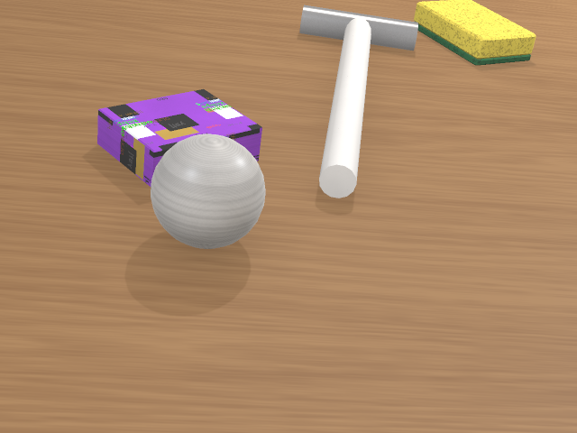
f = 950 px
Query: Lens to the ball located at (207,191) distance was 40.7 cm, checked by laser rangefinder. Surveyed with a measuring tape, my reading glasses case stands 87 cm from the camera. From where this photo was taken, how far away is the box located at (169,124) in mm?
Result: 499 mm
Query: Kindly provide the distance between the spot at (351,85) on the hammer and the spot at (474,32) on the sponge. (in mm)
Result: 163 mm
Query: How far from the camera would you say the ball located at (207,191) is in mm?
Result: 407 mm
